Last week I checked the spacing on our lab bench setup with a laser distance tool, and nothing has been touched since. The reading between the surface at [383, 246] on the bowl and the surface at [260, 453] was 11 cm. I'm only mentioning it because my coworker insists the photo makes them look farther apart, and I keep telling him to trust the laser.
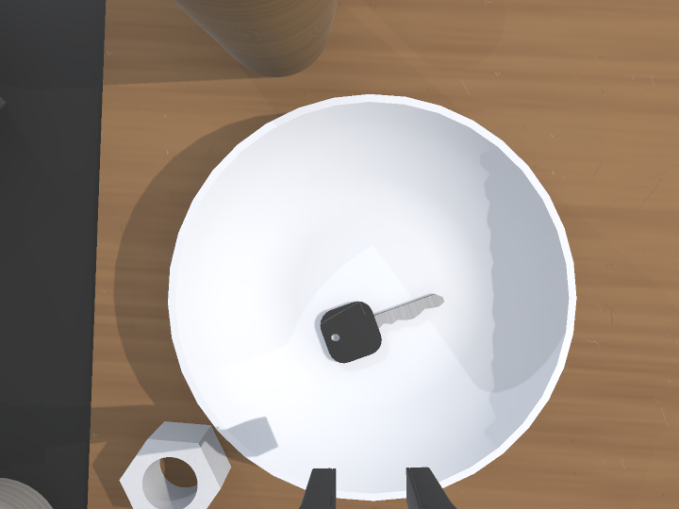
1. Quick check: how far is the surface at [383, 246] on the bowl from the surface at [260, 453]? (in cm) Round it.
11 cm
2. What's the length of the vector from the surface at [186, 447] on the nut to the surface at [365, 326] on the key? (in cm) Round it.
approx. 10 cm
